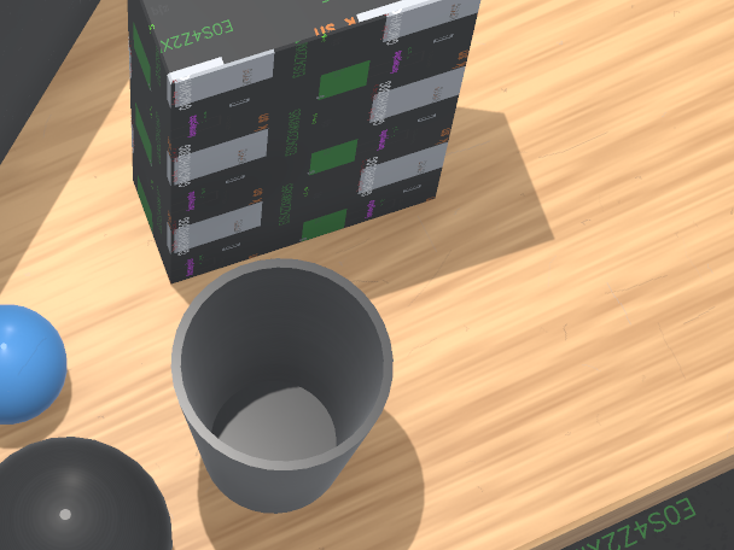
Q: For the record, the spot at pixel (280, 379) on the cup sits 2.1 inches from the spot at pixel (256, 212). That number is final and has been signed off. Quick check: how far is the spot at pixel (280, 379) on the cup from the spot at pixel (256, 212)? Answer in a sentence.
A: I get 2.1 inches.
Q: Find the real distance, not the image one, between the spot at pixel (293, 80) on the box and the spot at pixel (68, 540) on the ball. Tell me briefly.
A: Straight line: 5.6 inches.
